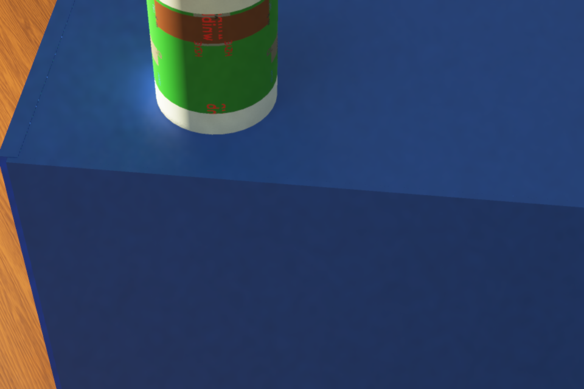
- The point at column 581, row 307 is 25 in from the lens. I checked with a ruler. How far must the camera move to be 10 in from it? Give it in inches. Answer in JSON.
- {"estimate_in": 15}
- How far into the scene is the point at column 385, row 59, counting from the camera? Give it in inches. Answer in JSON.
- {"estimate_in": 25.7}
